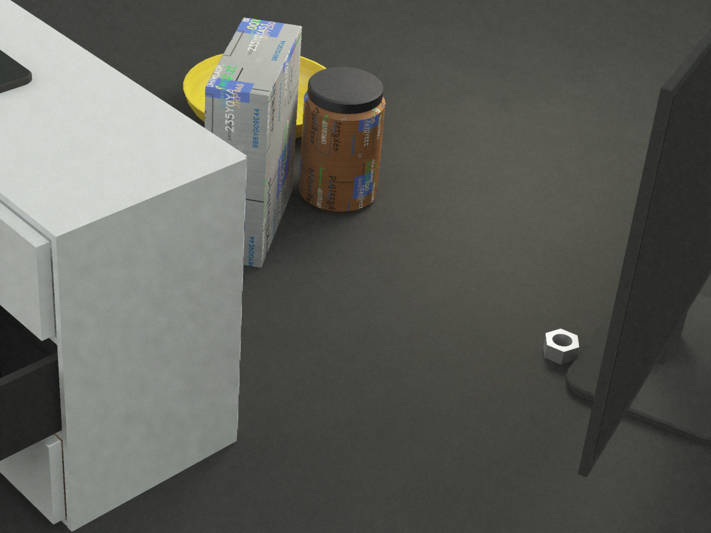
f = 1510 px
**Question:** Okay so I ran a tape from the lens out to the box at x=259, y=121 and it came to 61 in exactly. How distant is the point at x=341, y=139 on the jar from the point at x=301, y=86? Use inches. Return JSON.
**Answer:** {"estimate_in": 11}

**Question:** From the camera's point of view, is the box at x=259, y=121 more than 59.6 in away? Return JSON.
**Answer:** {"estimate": true}

